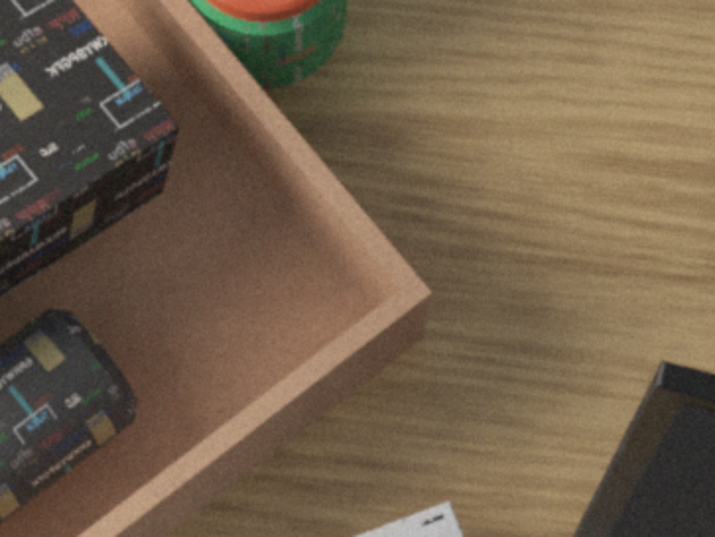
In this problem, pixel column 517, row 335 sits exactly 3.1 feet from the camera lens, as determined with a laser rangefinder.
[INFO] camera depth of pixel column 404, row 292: 2.9 feet
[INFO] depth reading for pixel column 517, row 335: 3.1 feet
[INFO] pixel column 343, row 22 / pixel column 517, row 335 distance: 0.4 feet
